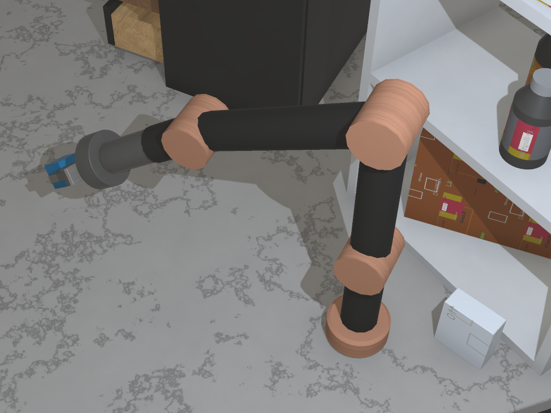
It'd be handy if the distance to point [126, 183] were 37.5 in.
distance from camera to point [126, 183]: 51.8 in
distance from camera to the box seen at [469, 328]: 43.2 in
